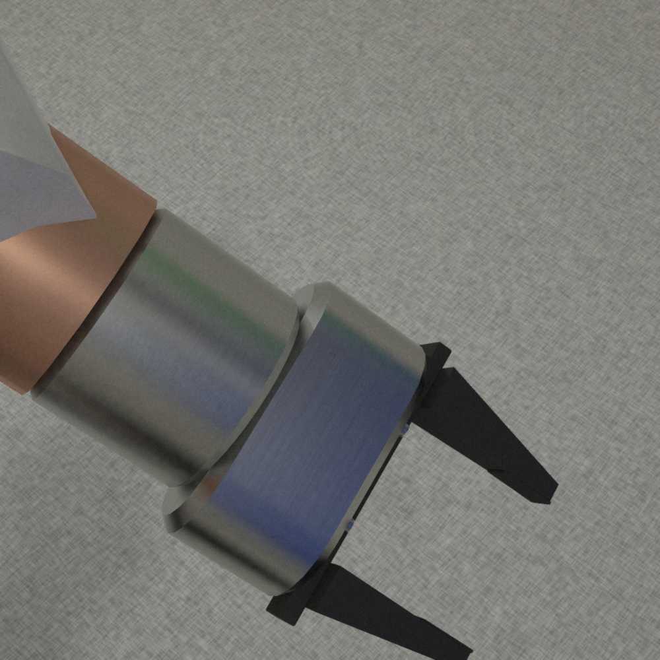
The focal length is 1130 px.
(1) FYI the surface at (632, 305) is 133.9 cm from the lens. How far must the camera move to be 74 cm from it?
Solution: 59.9 cm
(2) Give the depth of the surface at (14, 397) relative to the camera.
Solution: around 127.9 cm
